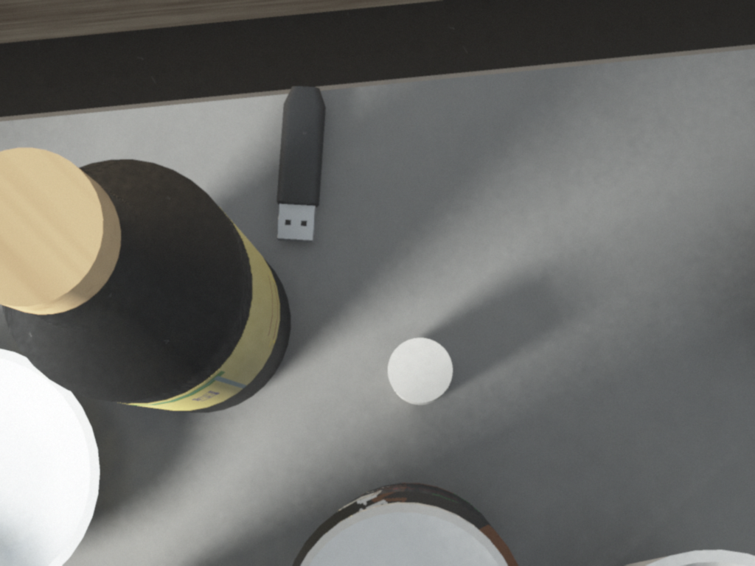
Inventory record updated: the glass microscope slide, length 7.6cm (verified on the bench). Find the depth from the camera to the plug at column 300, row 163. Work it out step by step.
Real span ≈ 5.2 cm
Opposite edges: (295, 241), (305, 86)
Apparent span = √((305 - 295)² + (241 - 86)²) = 155 px
Focal length ≈ 1560 px
Depth = focal length × real span / apparent span = 1560 × 5.2 / 155 = 52.3 cm
